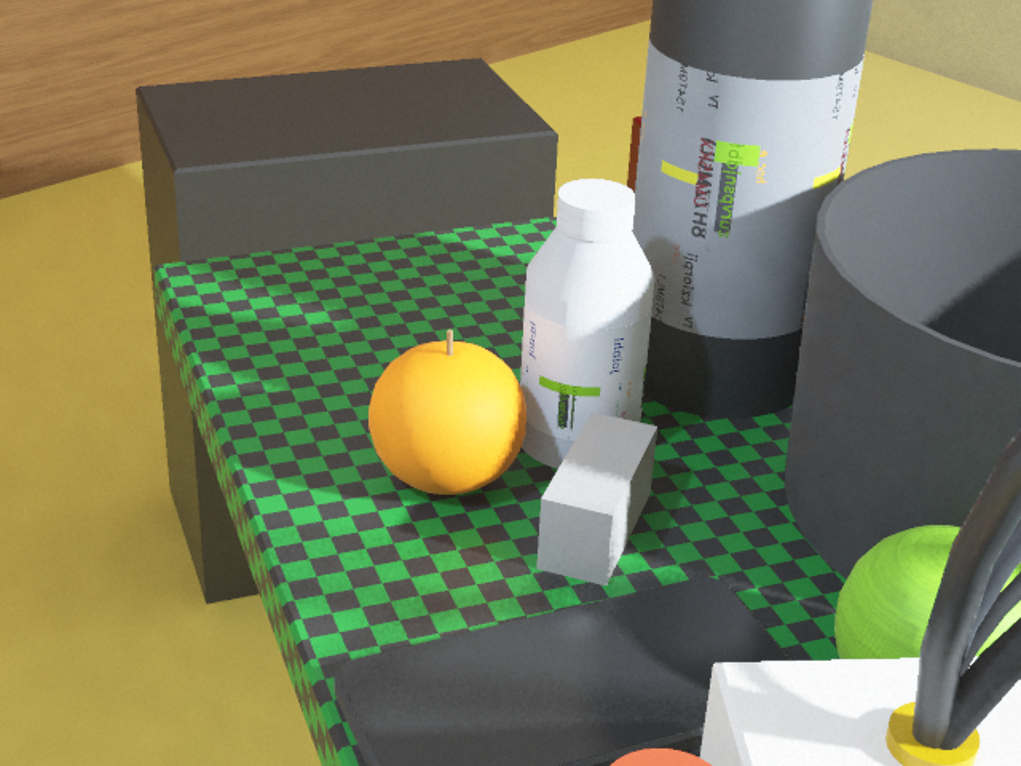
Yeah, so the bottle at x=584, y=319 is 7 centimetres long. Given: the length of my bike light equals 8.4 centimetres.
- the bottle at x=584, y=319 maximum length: 7 centimetres
